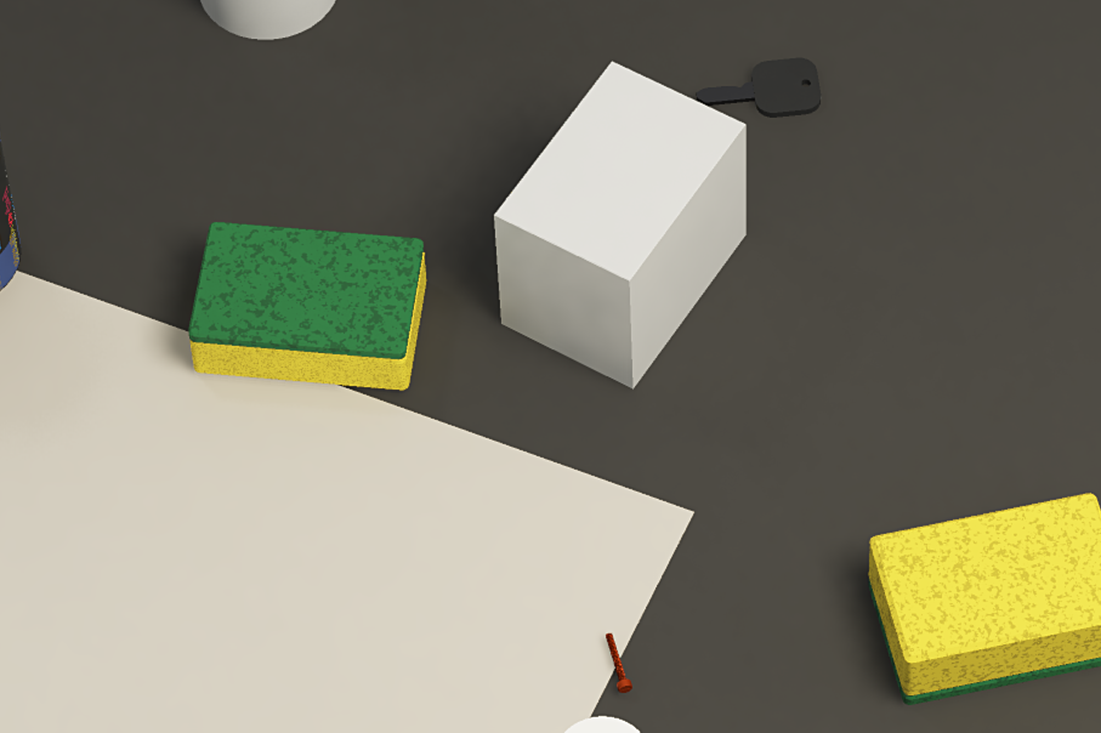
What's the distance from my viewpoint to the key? 217 centimetres.
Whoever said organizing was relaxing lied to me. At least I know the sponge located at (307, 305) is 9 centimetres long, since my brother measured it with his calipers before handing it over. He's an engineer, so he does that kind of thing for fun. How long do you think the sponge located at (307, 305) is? 9 centimetres.
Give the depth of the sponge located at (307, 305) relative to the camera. 208 centimetres.
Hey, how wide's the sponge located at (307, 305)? 6 centimetres.
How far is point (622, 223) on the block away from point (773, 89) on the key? 15 centimetres.
